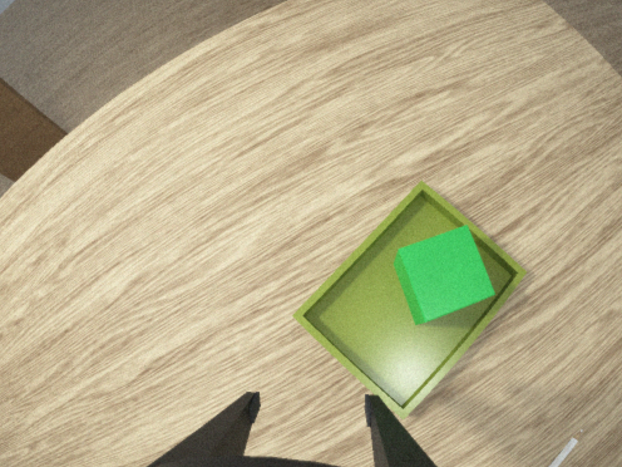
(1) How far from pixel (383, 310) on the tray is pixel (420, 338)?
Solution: Approx. 3.4 cm
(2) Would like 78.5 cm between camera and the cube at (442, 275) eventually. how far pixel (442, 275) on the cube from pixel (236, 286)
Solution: Approx. 15.4 cm
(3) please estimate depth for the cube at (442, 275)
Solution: Approx. 20.1 cm
